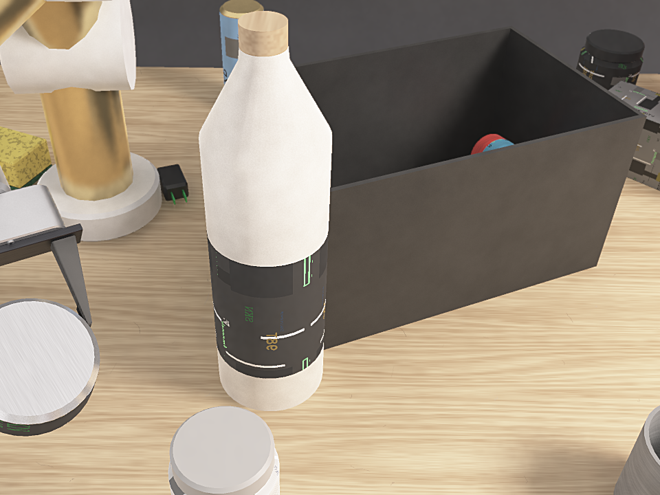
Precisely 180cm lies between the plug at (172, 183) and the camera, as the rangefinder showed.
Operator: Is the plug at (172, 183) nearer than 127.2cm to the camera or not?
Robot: No.
